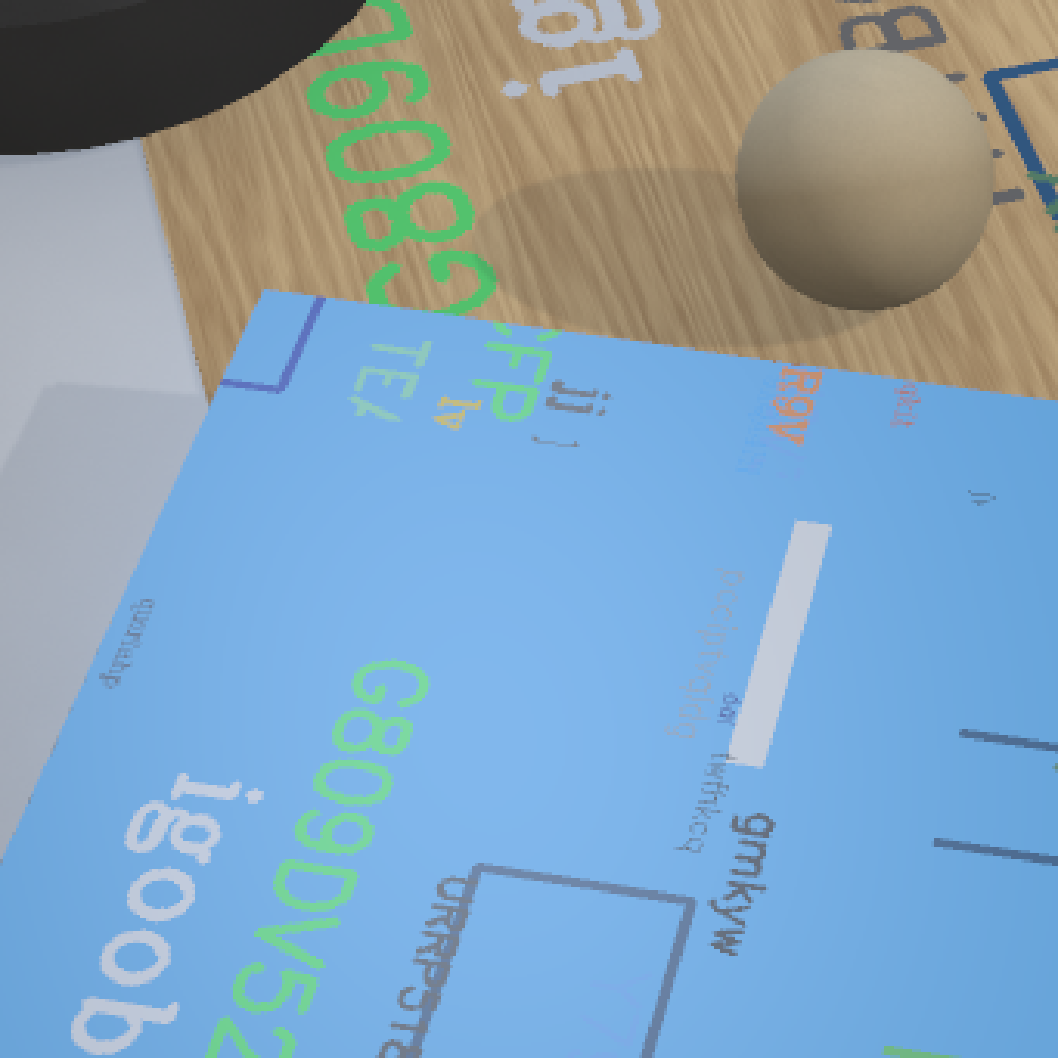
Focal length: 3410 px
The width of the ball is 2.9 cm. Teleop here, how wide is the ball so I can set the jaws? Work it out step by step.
Real size = 2.9 cm (from the question)
There's nothing to calculate: the width is 2.9 cm.
